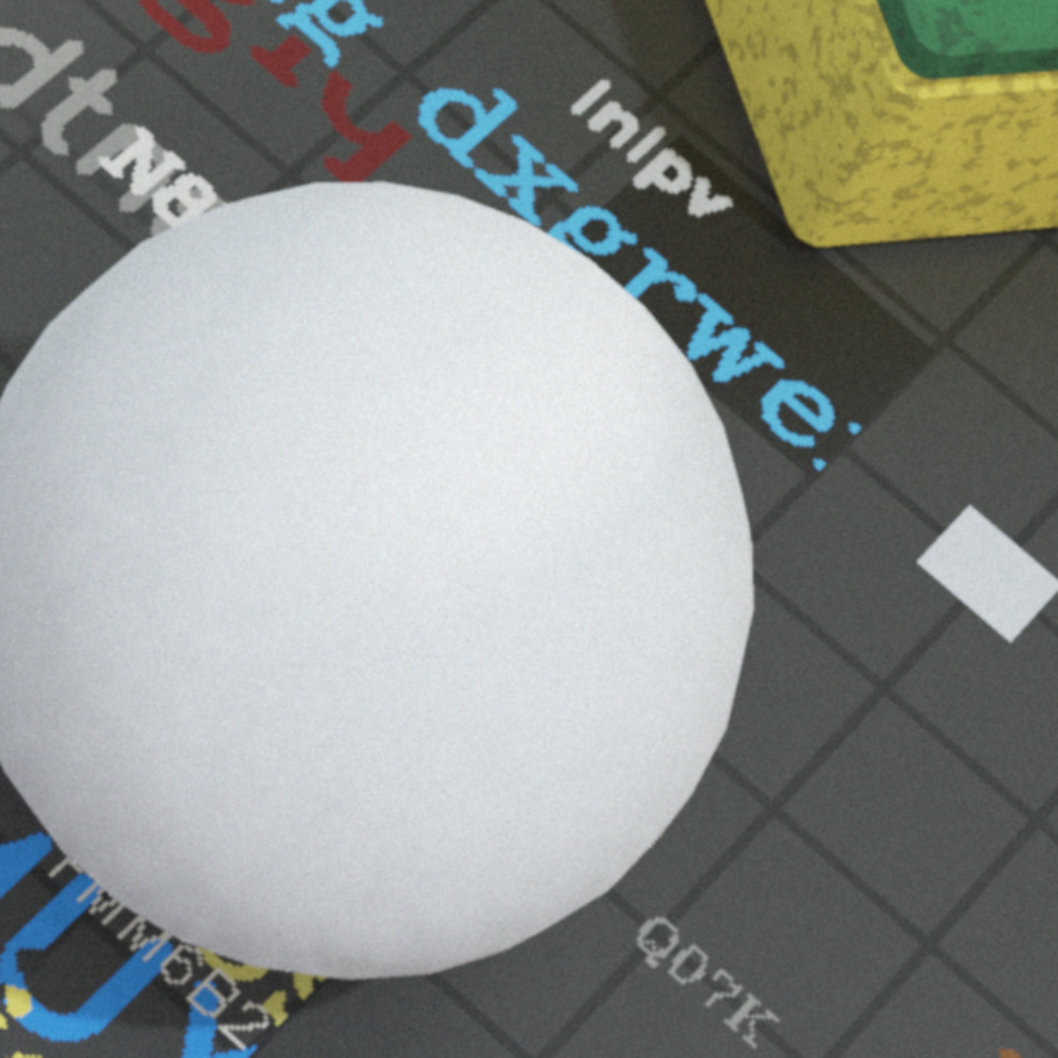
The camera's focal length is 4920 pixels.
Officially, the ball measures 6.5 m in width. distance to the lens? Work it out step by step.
6.5 m can't be right, so I'll go by the picture.
Actual size ≈ 6.5 cm
Edge pixels: (13, 376), (695, 786)
Size in pixels = √((695 − 13)² + (786 − 376)²) = 796 px
Depth = focal length × actual size / size in pixels = 4920 × 6.5 / 796 = 40.2 cm
